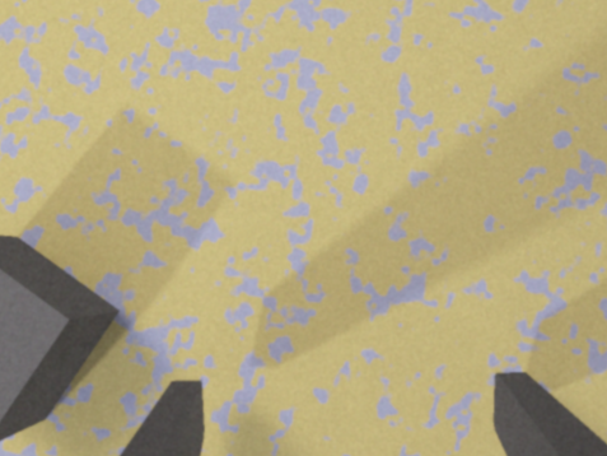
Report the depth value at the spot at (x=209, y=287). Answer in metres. 0.188 m
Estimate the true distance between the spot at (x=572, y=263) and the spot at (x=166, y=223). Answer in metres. 0.096 m
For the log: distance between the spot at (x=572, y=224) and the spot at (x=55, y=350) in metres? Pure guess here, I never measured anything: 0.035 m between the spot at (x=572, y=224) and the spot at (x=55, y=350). 0.118 m
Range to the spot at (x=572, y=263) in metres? 0.181 m
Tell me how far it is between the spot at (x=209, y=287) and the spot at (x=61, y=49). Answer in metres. 0.07 m
